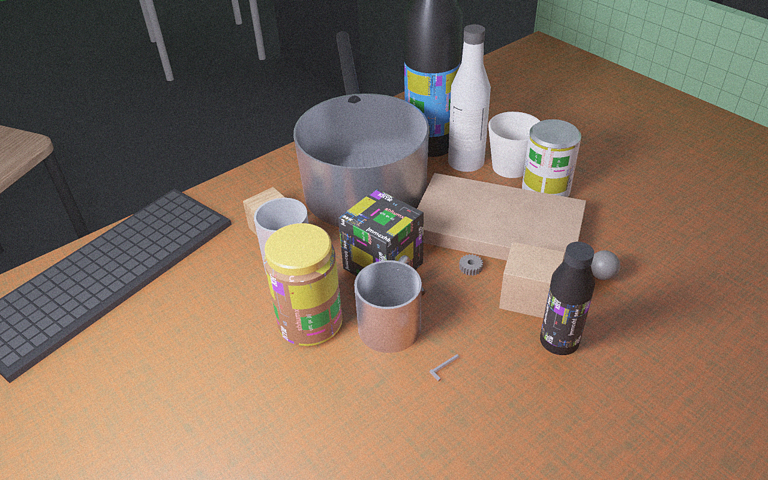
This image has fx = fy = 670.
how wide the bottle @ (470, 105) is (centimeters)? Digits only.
5.8
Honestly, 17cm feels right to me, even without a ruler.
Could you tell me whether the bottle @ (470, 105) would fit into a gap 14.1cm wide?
yes
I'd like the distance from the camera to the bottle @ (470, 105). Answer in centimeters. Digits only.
100.3
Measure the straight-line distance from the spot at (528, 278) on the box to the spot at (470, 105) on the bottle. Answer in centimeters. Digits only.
31.7
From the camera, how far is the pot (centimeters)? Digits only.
111.4
